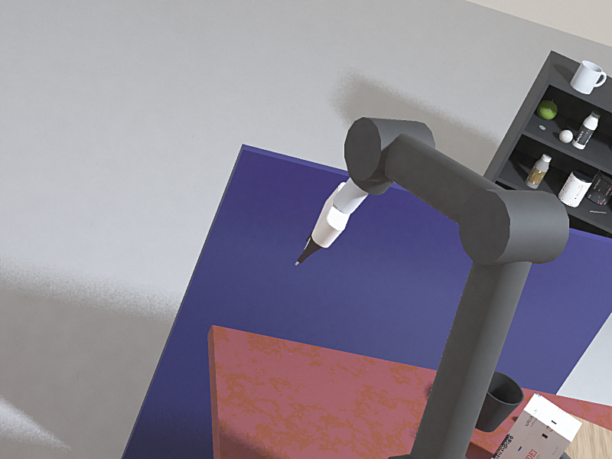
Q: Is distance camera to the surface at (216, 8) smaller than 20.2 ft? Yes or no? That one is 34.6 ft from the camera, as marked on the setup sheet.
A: no
